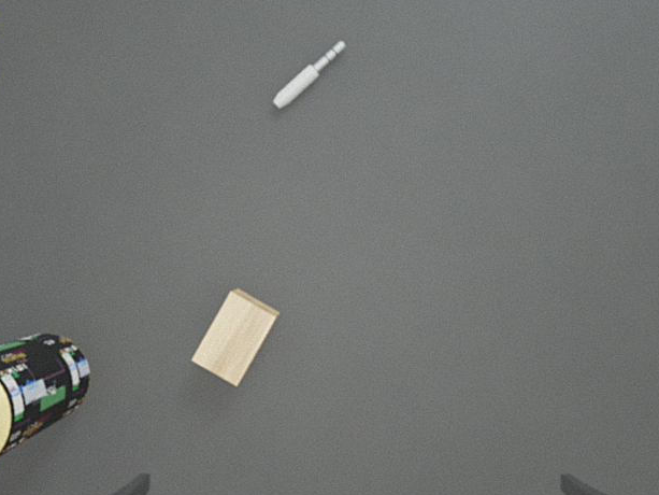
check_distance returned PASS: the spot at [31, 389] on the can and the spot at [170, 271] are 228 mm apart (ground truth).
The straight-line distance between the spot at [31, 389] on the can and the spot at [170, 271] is 228 mm.
